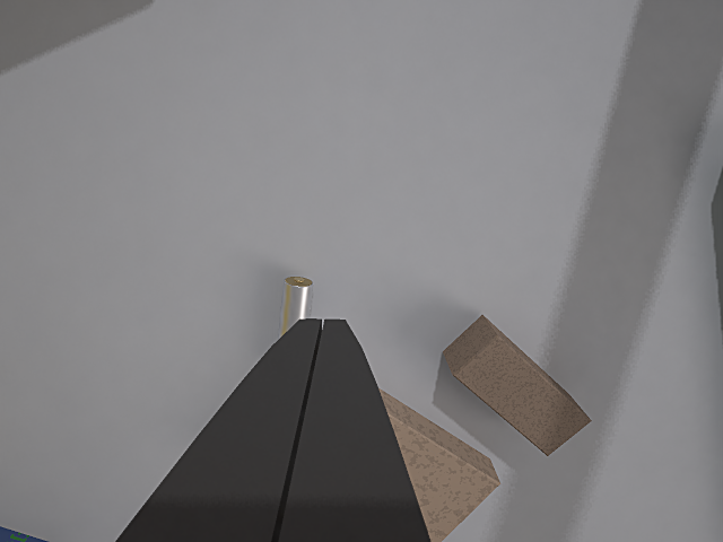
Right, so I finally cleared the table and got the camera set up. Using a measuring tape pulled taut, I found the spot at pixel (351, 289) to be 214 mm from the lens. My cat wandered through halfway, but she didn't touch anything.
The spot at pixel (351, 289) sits 214 mm from the camera.
